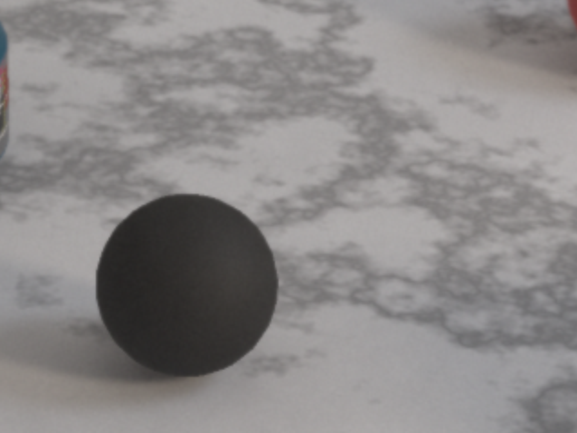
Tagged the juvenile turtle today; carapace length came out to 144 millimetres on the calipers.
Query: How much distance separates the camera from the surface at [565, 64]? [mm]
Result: about 673 millimetres
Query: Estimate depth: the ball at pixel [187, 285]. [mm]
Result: about 481 millimetres
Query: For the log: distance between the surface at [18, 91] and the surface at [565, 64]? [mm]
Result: about 160 millimetres
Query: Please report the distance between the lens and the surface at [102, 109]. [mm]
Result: about 629 millimetres
